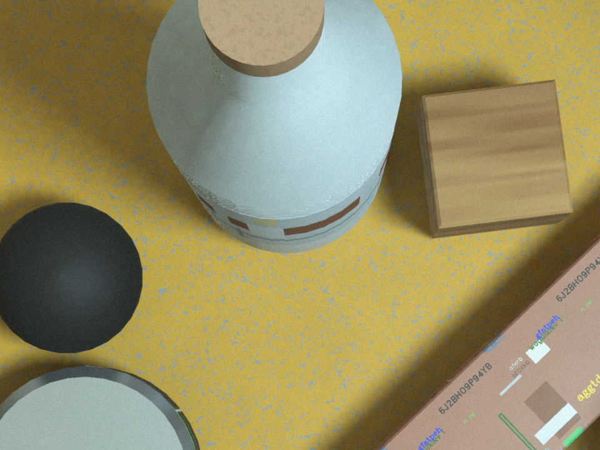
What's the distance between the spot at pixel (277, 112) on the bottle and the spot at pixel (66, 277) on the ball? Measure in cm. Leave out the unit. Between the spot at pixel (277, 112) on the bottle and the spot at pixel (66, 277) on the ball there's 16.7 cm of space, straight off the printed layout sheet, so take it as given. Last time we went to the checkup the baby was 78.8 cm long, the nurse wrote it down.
16.7

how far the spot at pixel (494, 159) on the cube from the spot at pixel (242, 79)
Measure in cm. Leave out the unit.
19.9

